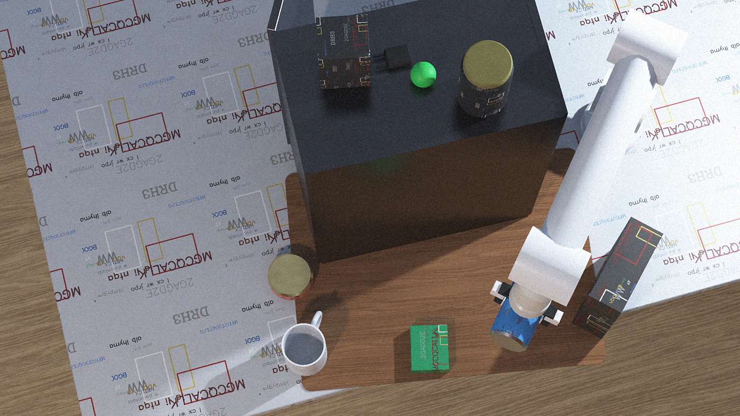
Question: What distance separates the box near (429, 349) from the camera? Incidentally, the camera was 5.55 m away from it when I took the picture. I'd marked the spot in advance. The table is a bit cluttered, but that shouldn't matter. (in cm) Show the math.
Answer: Depth ≈ 555.0 cm (from the question)
So the depth is 555.0 cm.
